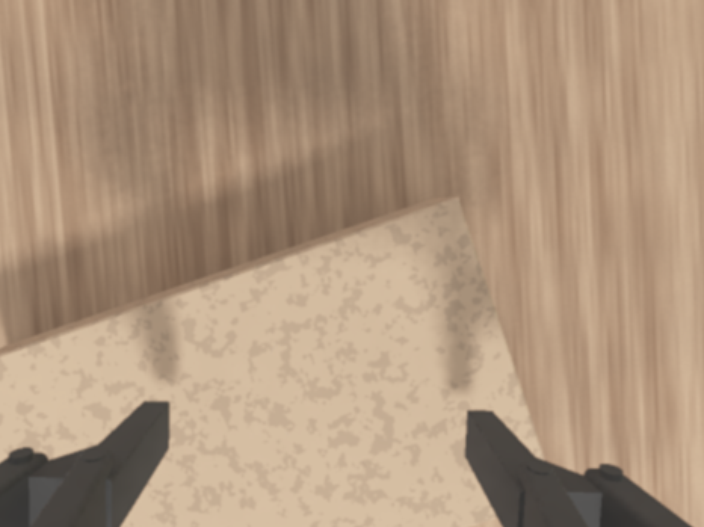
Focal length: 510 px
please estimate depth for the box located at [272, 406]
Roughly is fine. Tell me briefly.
Roughly 0.16 m from the viewpoint.
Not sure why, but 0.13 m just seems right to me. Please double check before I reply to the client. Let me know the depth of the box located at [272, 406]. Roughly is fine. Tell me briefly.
Approximately 0.16 m.
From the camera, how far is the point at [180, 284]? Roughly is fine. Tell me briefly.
About 0.2 m.
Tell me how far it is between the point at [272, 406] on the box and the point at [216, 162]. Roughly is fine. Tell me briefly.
I'd say 0.09 m.
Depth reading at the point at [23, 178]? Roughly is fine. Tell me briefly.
It's about 0.19 m away.
